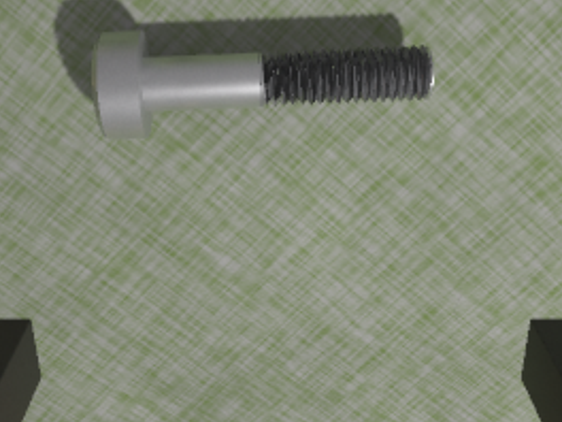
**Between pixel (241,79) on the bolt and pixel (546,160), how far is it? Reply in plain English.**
0.108 metres or so.

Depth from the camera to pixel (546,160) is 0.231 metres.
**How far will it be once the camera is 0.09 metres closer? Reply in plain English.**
That comes to 0.141 metres.

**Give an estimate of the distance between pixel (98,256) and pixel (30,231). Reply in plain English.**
I get 0.024 metres.

